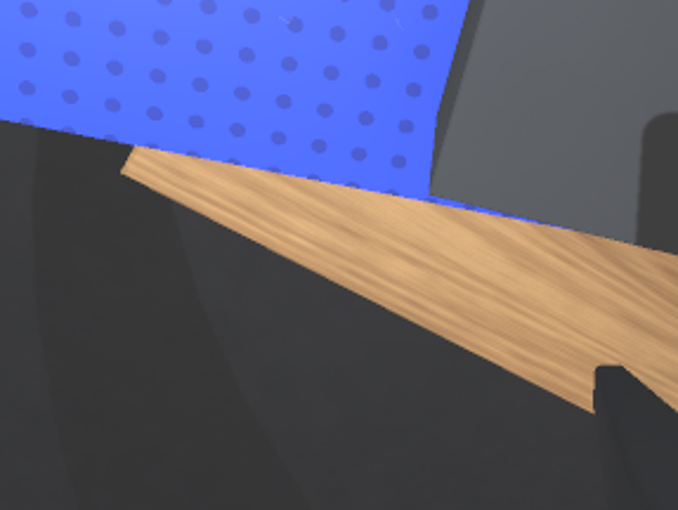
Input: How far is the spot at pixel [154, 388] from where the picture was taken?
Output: Roughly 154.1 centimetres.
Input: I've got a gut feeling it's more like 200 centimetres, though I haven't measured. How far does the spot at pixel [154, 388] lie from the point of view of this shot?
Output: The depth is 154.1 centimetres.
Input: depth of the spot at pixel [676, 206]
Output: Close to 31.5 centimetres.
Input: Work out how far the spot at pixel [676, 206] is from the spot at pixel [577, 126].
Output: Around 4.5 centimetres.
